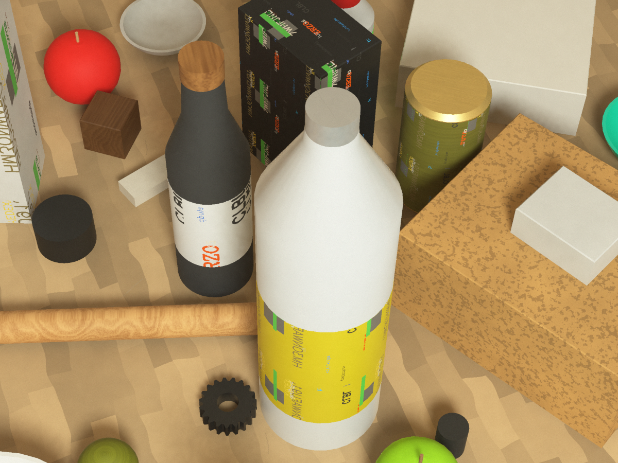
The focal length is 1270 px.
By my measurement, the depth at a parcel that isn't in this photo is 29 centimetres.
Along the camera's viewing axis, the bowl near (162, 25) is 116.3 centimetres out.
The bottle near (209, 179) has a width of 5.8 centimetres.
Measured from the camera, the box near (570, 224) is 88.2 centimetres away.
